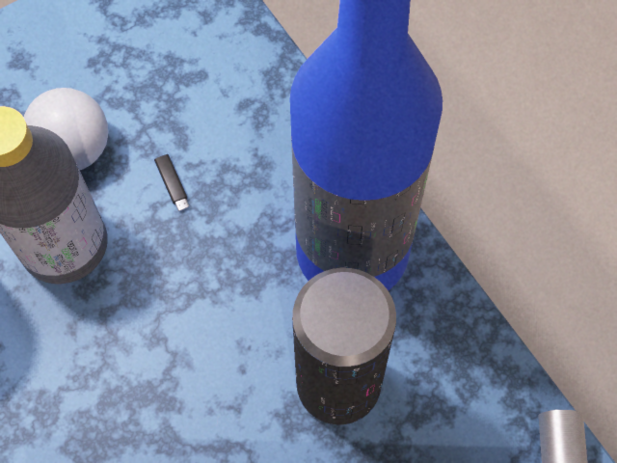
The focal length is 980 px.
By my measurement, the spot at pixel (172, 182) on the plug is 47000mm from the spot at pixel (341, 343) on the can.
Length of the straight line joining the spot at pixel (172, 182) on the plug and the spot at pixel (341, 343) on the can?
Roughly 231mm. The 47000mm figure must have the wrong number or unit.

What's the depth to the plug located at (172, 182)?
About 670mm.

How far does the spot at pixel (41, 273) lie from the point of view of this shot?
About 630mm.

